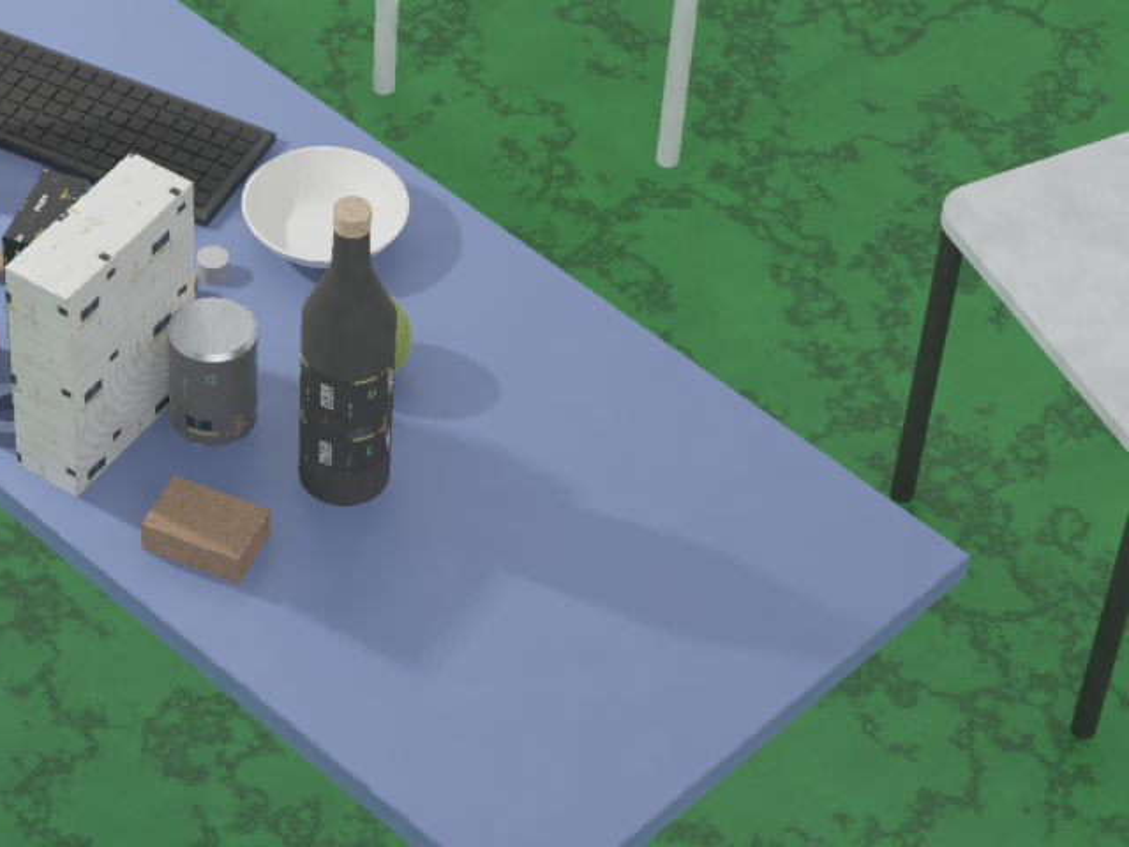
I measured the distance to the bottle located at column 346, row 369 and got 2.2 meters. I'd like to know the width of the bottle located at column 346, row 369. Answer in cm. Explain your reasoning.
Distance from the camera ≈ 220.0 cm, as given
Edge pixels: (300, 349), (393, 353)
Size in the image = √((393 − 300)² + (353 − 349)²) = 93 px
Focal length ≈ 3610 px
Actual size = distance from the camera × size in the image / focal length = 220.0 × 93 / 3610 = 5.7 cm
